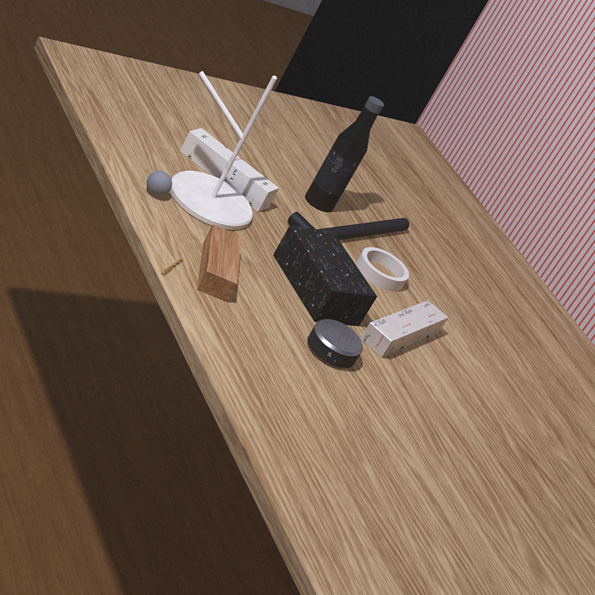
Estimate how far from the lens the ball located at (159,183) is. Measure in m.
The depth is 2.2 meters.
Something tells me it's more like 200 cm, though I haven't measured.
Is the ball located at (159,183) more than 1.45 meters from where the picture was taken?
yes
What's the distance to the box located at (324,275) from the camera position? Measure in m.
The depth is 2.14 meters.
